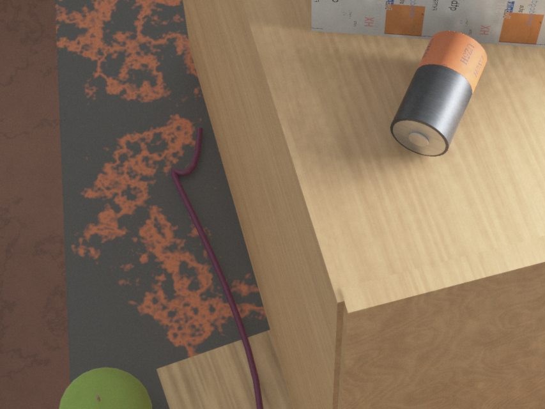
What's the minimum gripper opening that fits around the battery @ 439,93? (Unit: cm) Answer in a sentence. Measured across, the battery @ 439,93 comes to 3.2 cm.
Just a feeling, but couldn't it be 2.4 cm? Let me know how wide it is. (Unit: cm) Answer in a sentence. The battery @ 439,93 has a width of 3.2 cm.
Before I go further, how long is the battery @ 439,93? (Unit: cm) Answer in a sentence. The true length of the battery @ 439,93, not its pixel size, is 6.8 cm.
